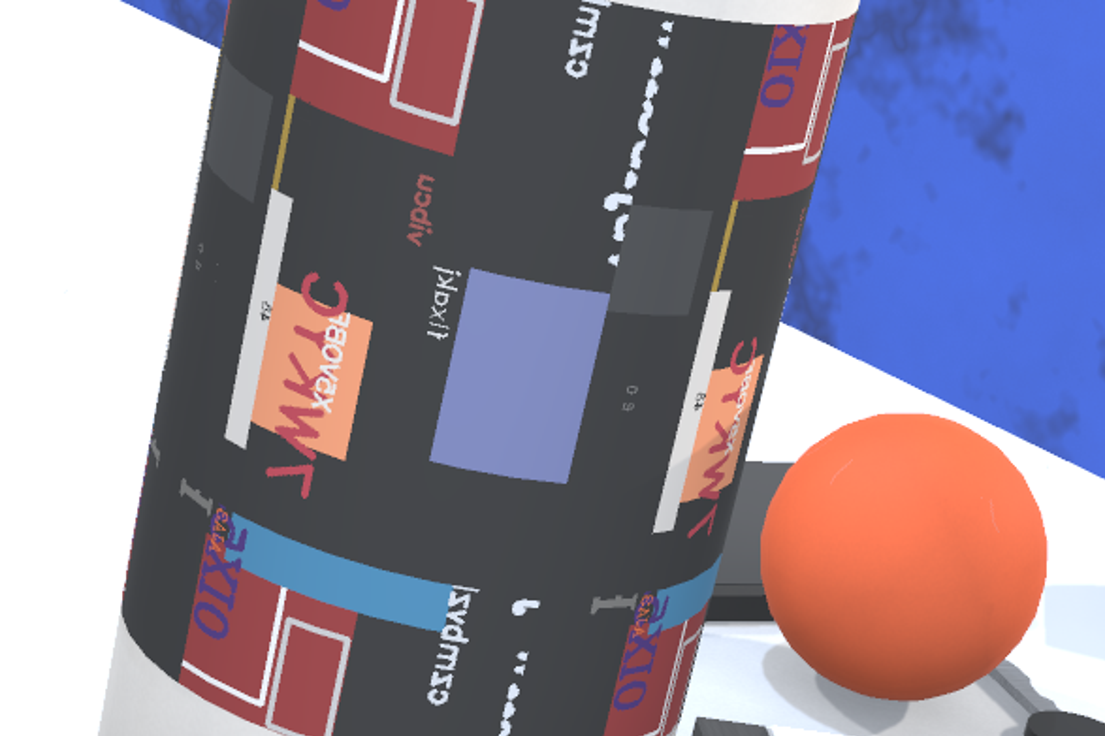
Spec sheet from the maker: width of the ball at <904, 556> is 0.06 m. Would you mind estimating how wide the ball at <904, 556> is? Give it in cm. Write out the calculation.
Physical span = 6.0 cm (given)
There's nothing to calculate: the width is 6.0 cm.
